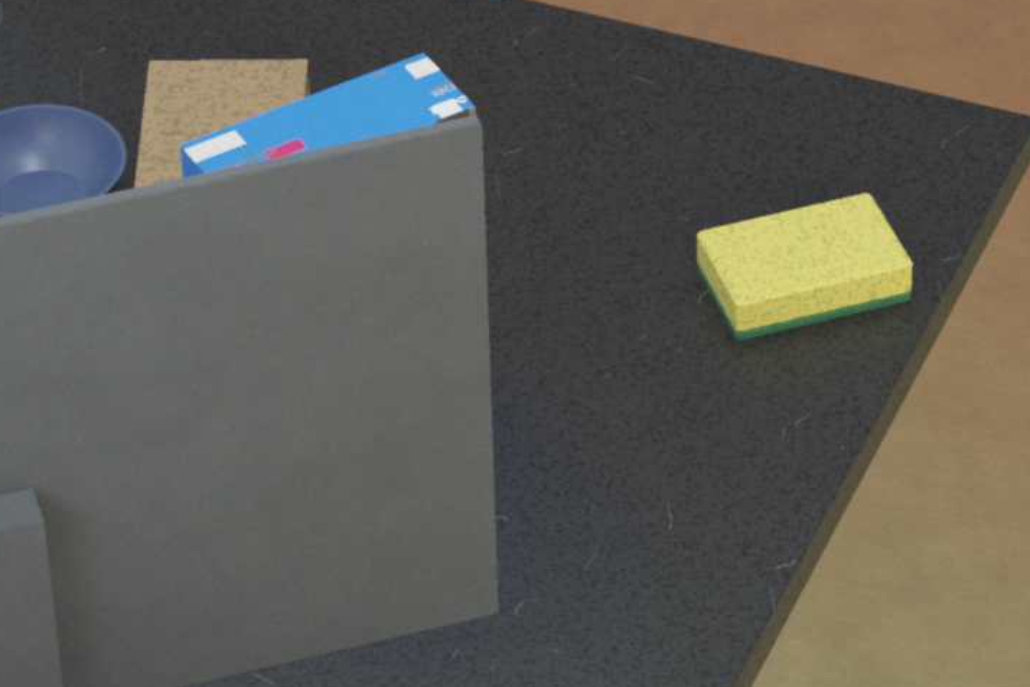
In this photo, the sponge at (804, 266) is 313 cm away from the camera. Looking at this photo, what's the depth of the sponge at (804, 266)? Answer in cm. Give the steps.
Depth = 313.0 cm (as stated)
Answer: 313.0 cm
